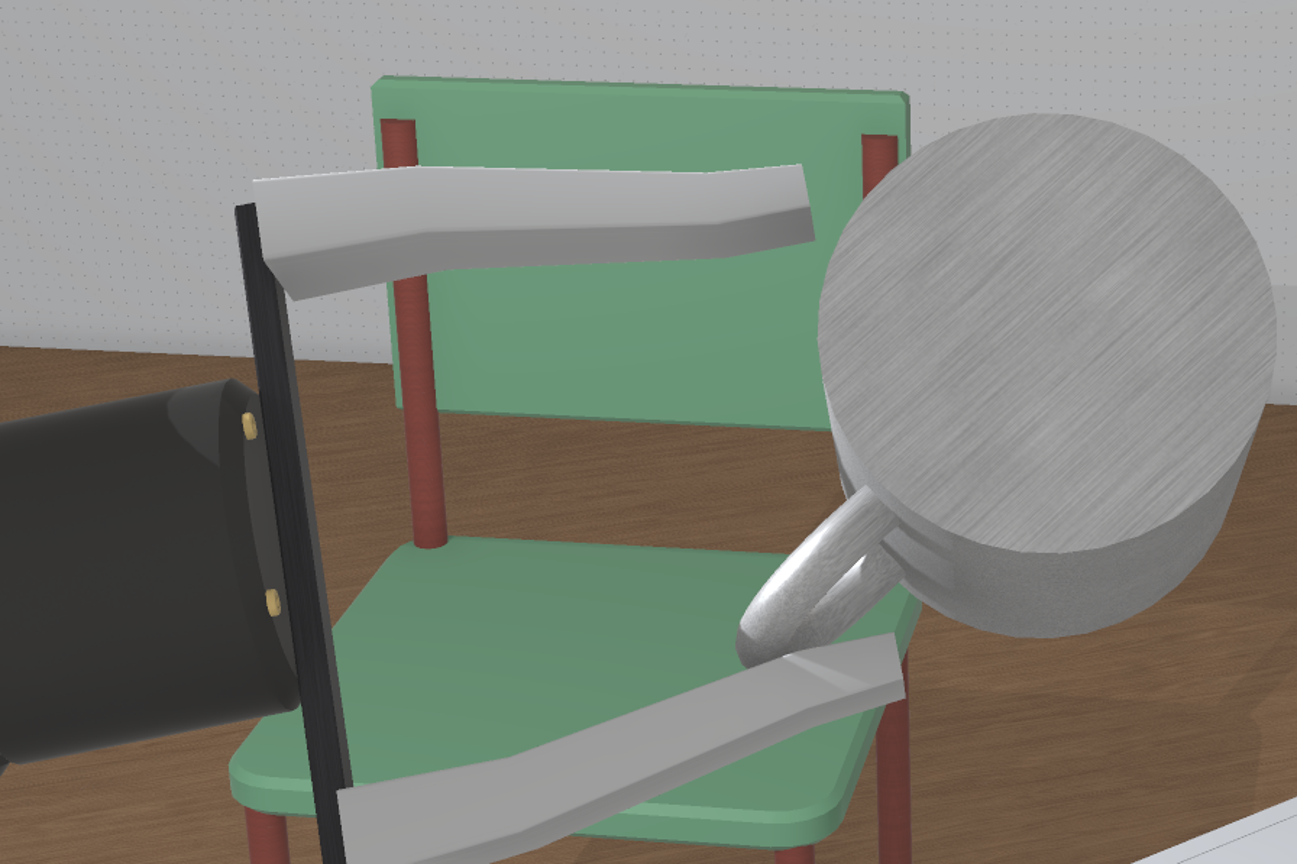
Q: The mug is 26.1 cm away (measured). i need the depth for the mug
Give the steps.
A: Distance from the camera ≈ 26.1 cm (as stated)
So the depth is 26.1 cm.
